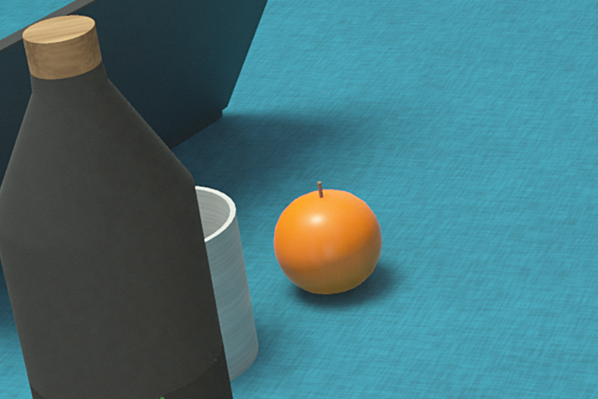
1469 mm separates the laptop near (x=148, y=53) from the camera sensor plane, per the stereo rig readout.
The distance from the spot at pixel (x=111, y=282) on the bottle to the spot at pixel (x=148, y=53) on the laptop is 587 mm.
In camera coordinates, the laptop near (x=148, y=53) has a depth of 1469 mm.
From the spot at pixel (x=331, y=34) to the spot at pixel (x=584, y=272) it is 540 mm.
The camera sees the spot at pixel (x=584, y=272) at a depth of 1343 mm.
